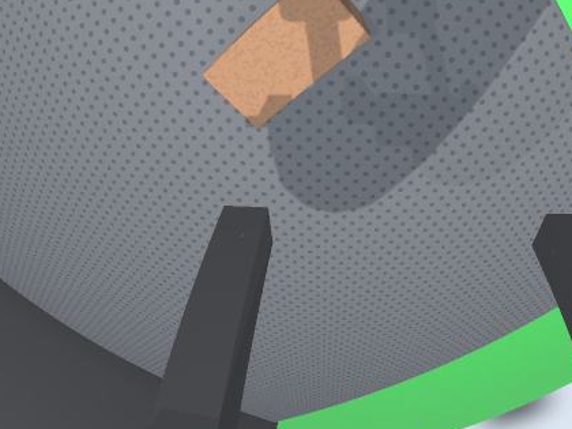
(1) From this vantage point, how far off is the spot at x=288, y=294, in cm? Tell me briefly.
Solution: 52.2 centimetres, roughly.
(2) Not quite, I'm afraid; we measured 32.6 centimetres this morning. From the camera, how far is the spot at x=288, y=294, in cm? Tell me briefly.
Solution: From what you told me, 32.6 centimetres.
